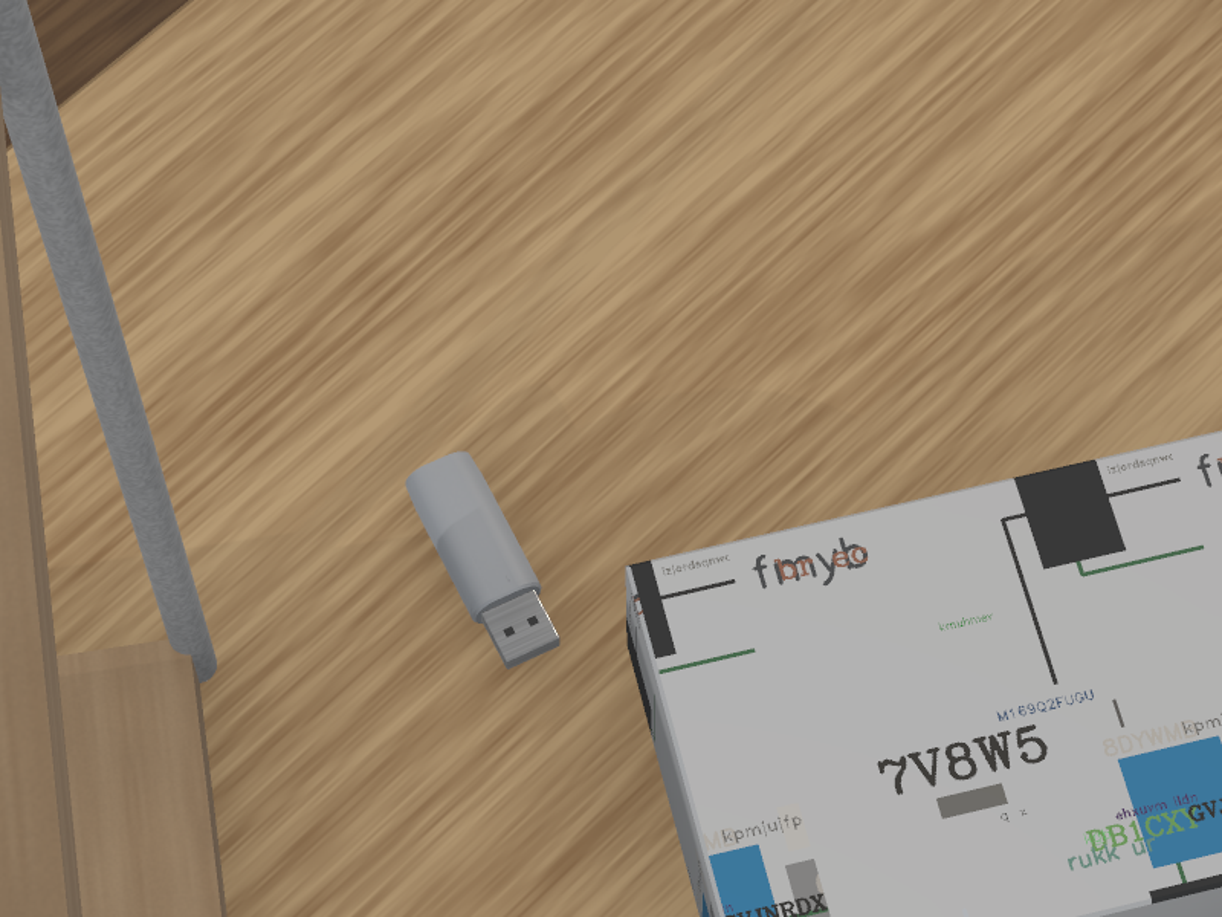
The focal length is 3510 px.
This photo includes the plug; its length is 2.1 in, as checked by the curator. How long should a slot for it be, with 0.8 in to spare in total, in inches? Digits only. 2.9
